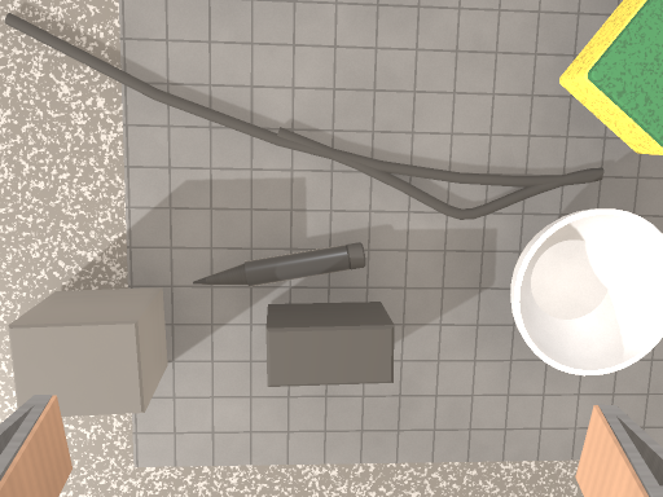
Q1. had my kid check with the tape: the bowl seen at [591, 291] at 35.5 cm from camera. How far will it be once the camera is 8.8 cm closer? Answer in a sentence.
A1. It works out to 26.7 cm.

